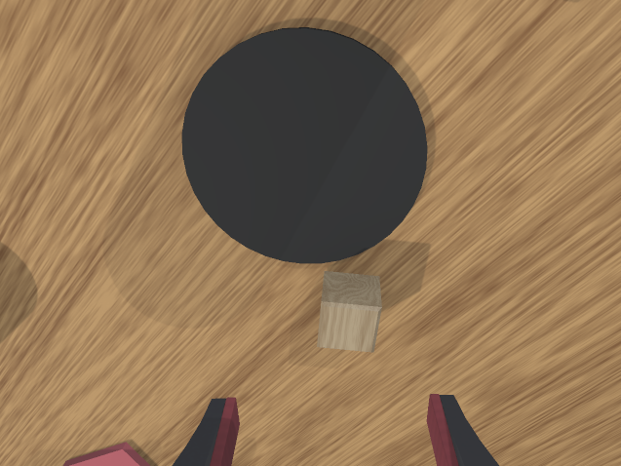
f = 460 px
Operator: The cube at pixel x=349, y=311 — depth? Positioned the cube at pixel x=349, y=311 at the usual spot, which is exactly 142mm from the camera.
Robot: 142mm
